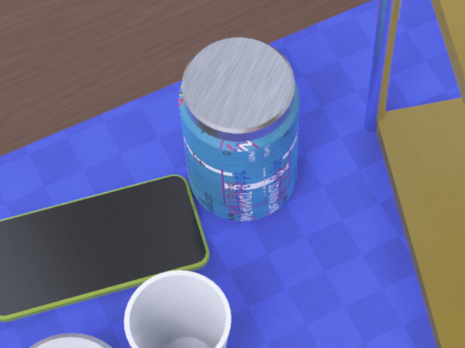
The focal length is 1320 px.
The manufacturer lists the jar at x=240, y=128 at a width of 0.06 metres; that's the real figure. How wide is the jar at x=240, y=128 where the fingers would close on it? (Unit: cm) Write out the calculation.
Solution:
Physical span ≈ 6.0 cm (from the question)
Answer: 6.0 cm
